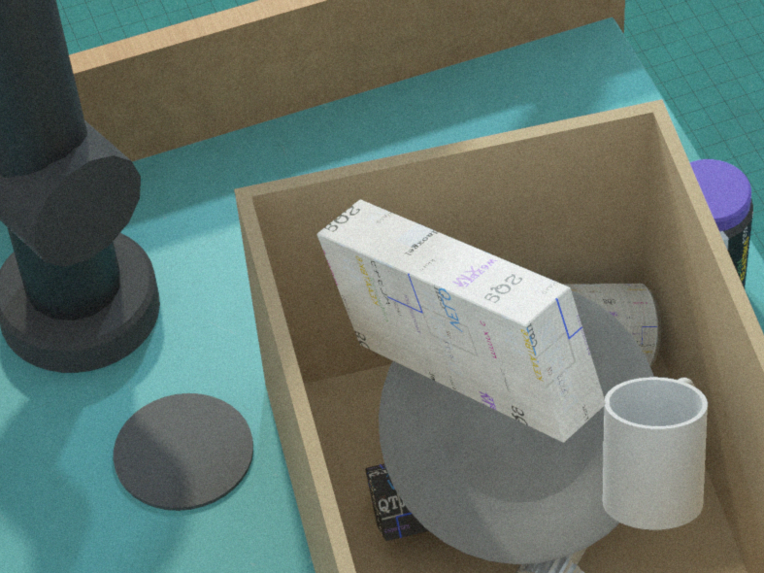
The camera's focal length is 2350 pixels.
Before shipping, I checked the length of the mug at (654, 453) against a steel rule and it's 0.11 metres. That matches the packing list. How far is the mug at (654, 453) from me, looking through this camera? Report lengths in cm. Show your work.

True size = 11.0 cm (from the question)
Endpoints: (653, 529), (656, 378)
Apparent size = √((656 − 653)² + (529 − 378)²) = 151 px
Depth = focal length × true size ÷ apparent size = 2350 × 11.0 ÷ 151 = 171.2 cm
